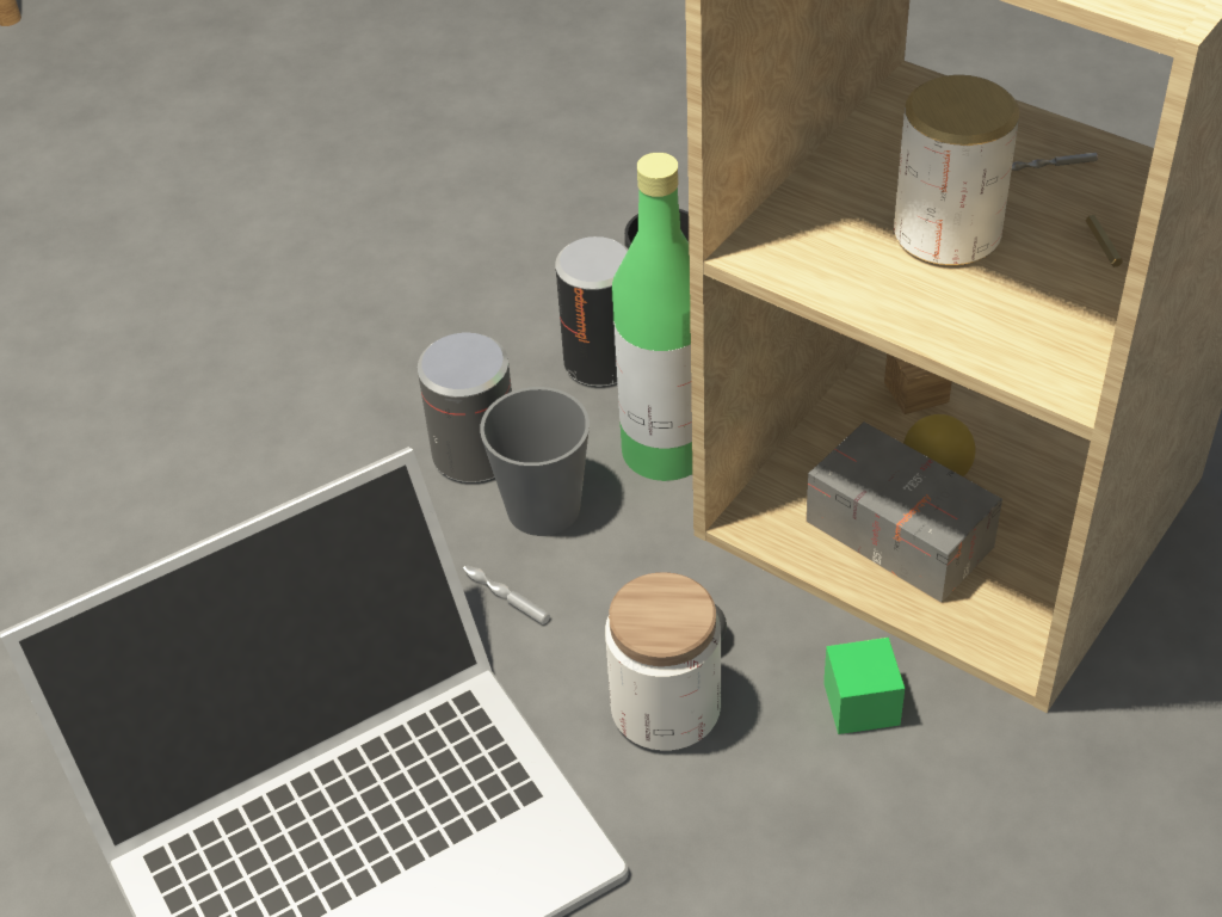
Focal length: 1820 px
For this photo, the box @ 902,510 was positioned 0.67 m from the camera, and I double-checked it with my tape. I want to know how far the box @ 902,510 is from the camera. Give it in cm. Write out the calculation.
Depth ≈ 67.0 cm (your figure)
No estimate is needed, so the answer is 67.0 cm.
